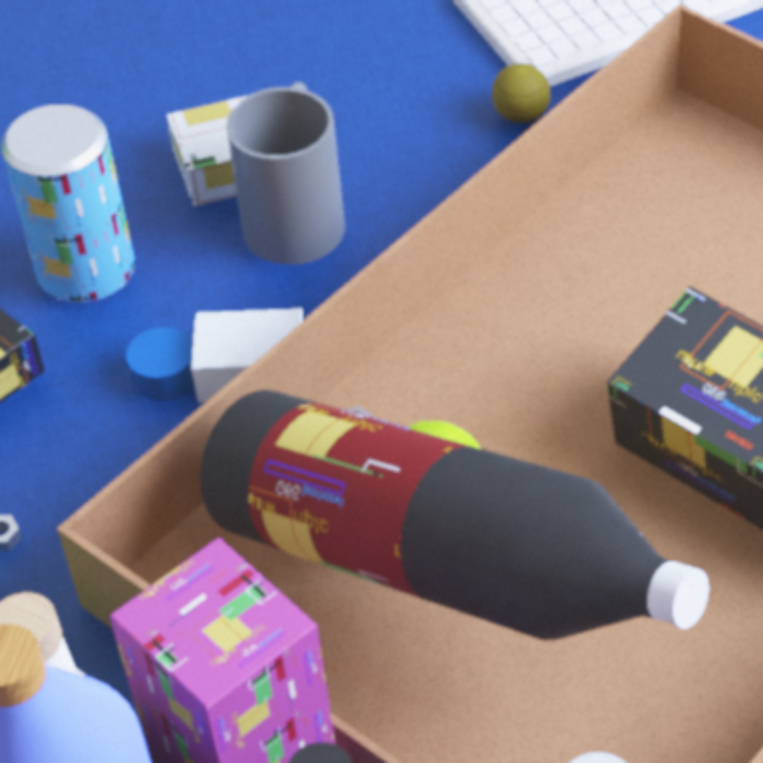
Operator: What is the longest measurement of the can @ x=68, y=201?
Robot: 0.4 ft
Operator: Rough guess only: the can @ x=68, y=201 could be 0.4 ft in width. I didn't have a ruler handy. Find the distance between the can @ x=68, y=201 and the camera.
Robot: 4.3 ft
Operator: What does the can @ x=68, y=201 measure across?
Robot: 0.2 ft
